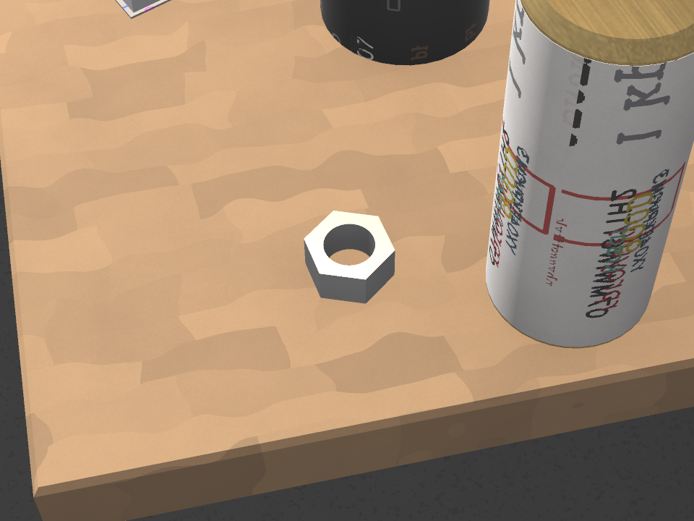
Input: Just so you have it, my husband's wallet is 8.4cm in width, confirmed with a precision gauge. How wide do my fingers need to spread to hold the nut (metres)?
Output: 0.029
